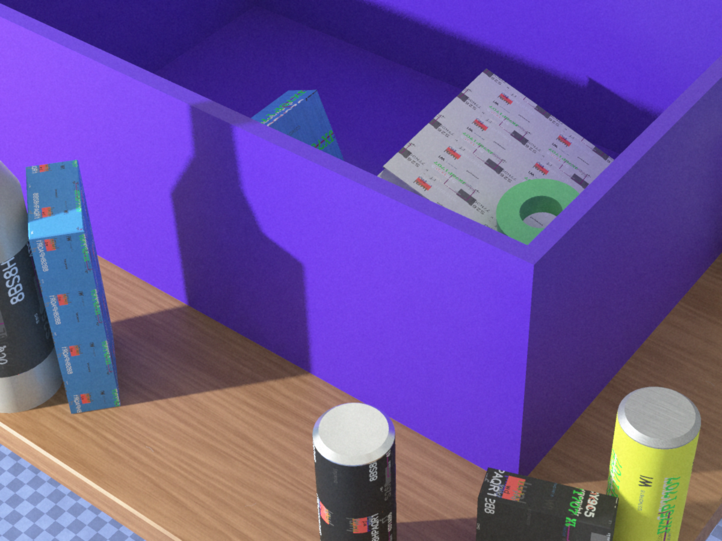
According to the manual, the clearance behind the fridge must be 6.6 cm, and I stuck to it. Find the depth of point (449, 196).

108.4 cm.

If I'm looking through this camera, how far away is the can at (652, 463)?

90.9 cm.

